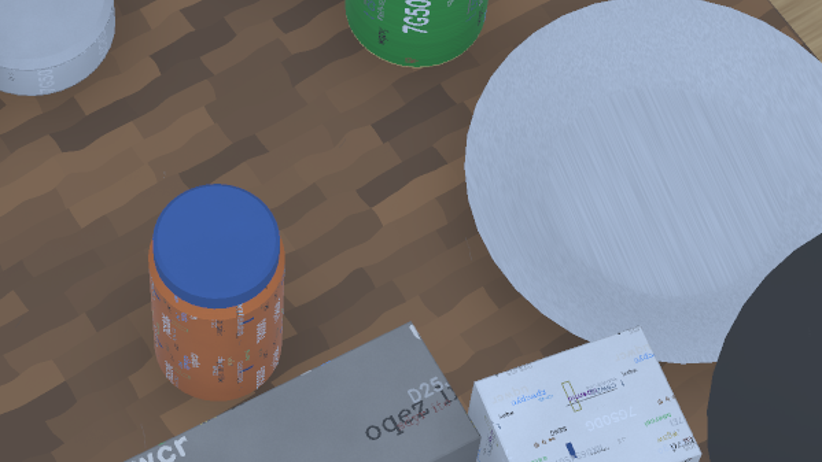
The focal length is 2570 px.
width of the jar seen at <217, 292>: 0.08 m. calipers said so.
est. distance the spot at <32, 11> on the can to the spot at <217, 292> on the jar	0.31 m
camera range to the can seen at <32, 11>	1.75 m
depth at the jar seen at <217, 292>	1.52 m
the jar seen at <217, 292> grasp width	0.08 m
